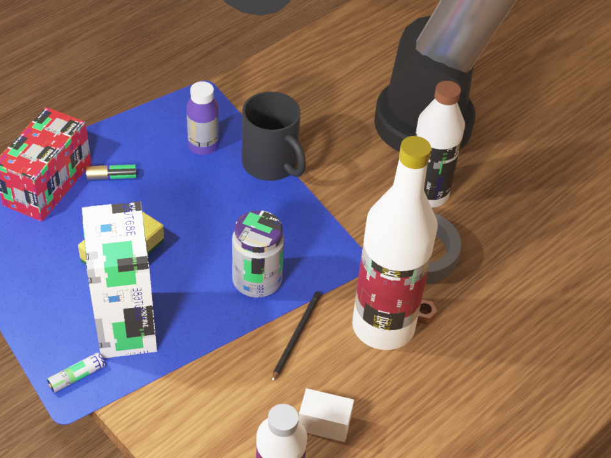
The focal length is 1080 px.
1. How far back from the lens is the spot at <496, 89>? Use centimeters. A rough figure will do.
around 160cm
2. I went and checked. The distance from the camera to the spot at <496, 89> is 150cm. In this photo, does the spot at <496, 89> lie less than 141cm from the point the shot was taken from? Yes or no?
no
